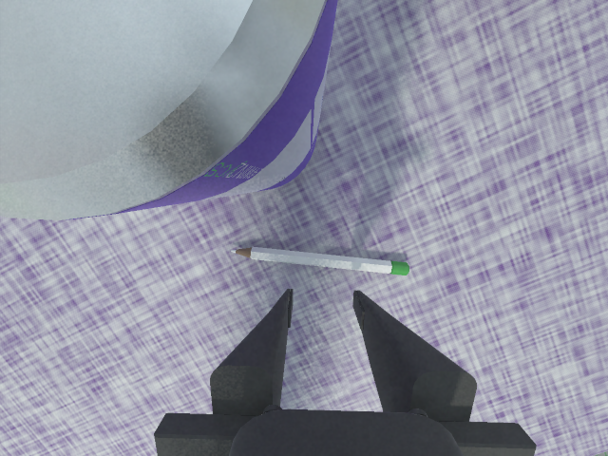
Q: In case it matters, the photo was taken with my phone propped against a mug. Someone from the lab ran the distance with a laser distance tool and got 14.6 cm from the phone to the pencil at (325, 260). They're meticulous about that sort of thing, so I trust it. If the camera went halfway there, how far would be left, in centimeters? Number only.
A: 7.3
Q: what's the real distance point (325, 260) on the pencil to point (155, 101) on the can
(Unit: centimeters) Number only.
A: 13.2
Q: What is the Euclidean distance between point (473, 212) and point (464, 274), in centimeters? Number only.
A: 4.1
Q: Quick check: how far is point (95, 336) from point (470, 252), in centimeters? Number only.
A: 26.9
